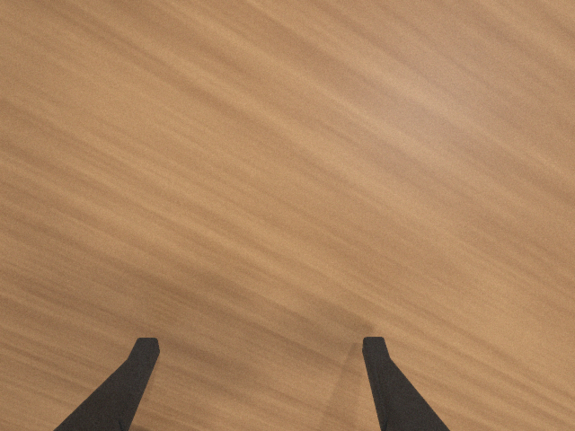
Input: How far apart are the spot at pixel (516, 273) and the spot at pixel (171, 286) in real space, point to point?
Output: 120 mm
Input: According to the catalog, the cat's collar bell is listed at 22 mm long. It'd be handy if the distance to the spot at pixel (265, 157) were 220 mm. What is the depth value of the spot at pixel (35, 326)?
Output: 143 mm
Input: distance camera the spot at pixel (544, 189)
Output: 121 mm
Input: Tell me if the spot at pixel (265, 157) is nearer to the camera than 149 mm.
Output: yes
